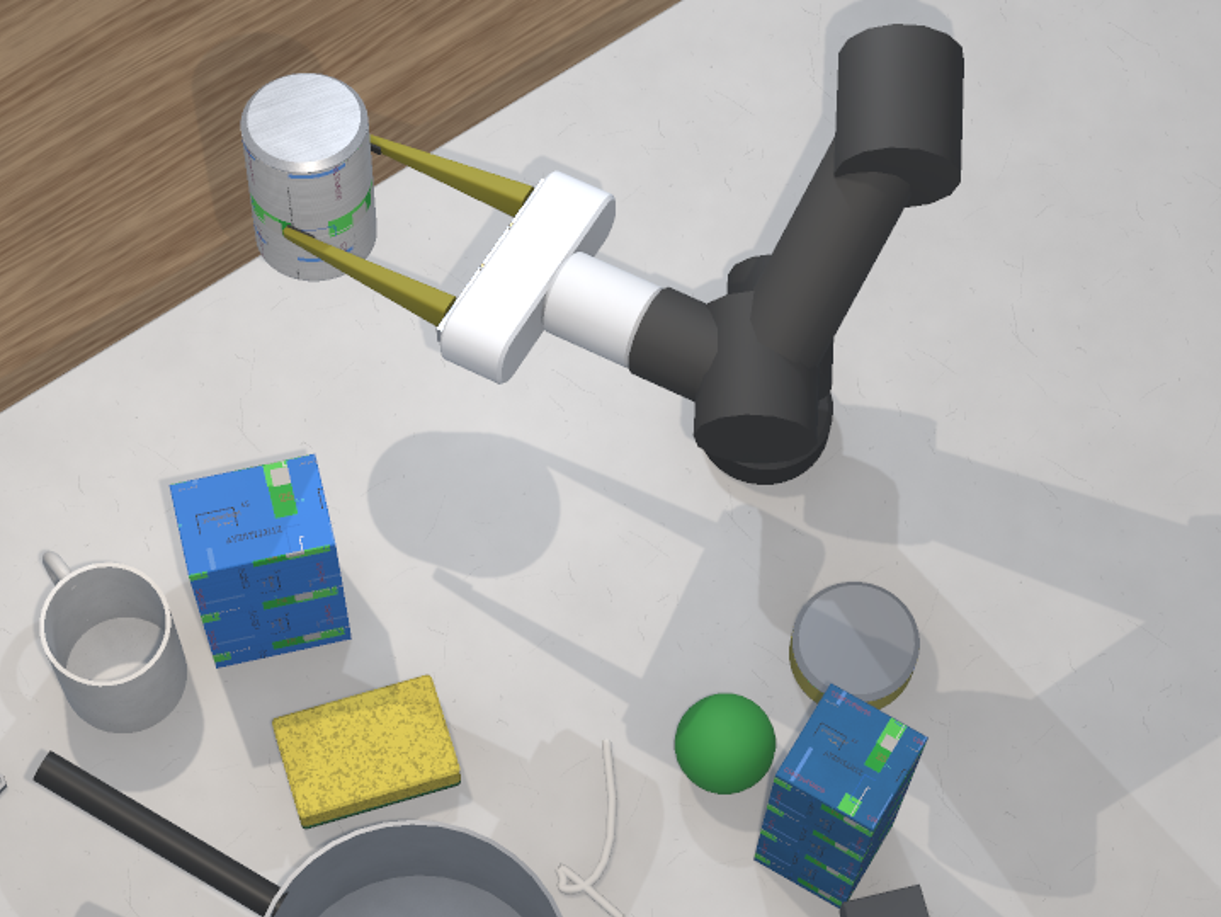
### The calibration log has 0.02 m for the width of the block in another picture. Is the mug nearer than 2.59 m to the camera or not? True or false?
true

